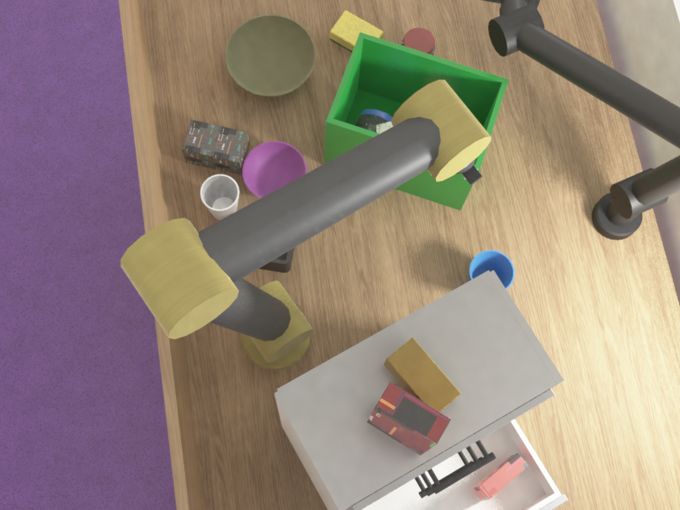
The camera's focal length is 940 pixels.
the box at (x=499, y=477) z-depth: 1.63 metres.
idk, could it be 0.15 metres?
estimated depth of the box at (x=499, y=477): 1.63 metres.
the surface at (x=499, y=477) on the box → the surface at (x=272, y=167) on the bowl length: 0.78 metres.
